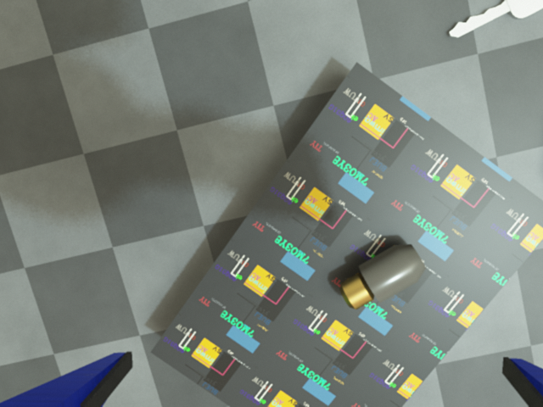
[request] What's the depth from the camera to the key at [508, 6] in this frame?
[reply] 20.6 cm.
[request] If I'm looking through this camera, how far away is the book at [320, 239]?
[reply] 21.3 cm.
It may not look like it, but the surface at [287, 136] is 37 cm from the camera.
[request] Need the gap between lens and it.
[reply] 37 cm.
